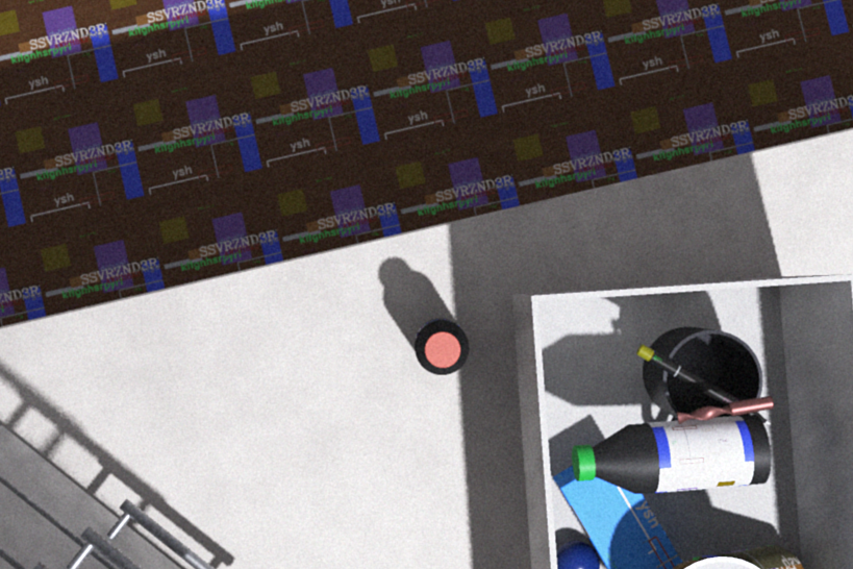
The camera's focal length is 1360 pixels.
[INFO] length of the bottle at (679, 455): 16 centimetres.
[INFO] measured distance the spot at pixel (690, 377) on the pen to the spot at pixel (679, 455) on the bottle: 8 centimetres.
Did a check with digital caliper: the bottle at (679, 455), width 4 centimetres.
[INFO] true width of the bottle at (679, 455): 4 centimetres.
